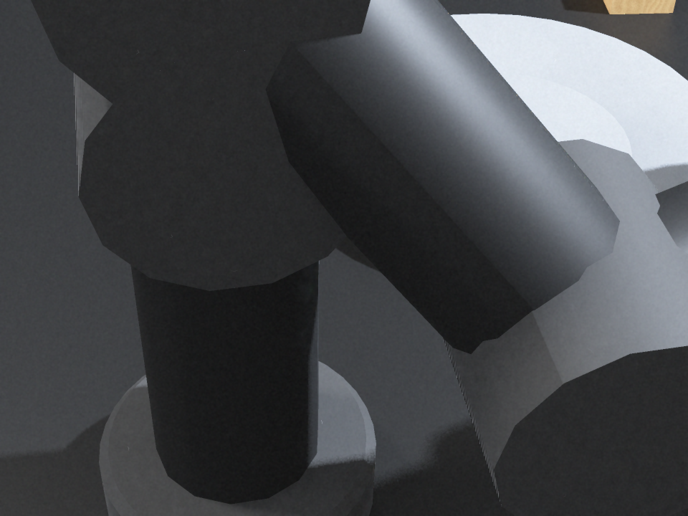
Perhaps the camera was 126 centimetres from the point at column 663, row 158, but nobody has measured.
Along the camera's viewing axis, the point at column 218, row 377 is 40 centimetres out.
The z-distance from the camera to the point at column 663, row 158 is 65 centimetres.
